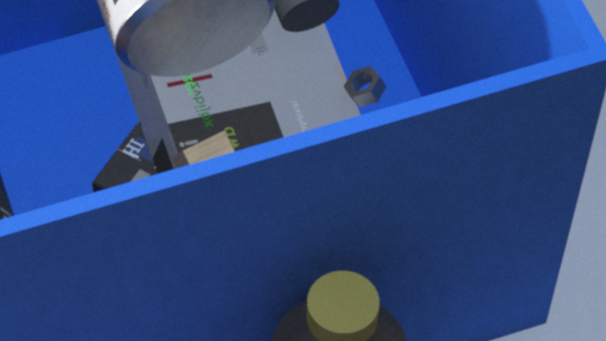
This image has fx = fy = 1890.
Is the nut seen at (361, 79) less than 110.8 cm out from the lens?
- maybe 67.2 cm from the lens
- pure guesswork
yep
